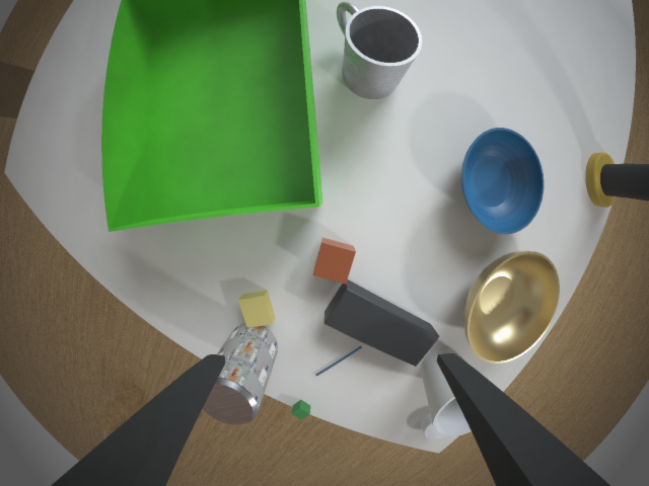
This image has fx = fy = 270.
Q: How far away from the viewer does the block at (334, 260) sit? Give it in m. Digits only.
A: 0.28
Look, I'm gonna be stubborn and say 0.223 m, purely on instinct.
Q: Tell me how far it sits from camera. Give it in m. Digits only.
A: 0.28
